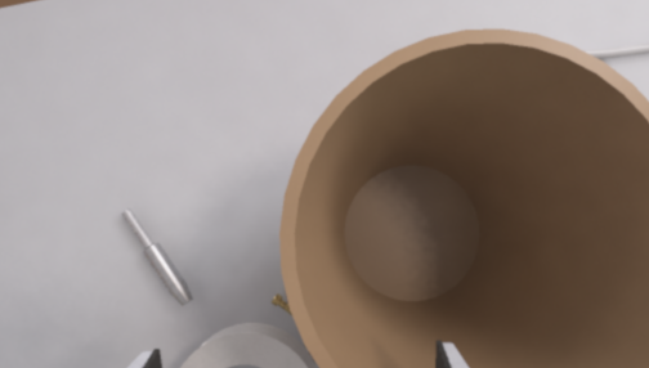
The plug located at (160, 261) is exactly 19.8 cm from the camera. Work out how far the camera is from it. It's 19.8 cm away.
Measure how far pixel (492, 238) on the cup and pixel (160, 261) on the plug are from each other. It comes to 13 cm.
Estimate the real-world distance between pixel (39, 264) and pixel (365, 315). 13.8 cm
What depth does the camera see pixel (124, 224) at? 20.7 cm.
